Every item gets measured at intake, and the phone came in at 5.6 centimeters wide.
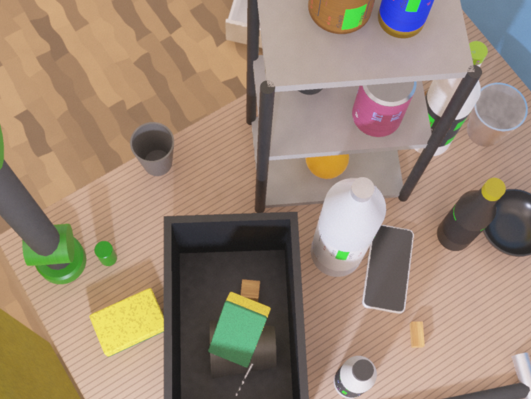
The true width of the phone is 5.6 centimeters.
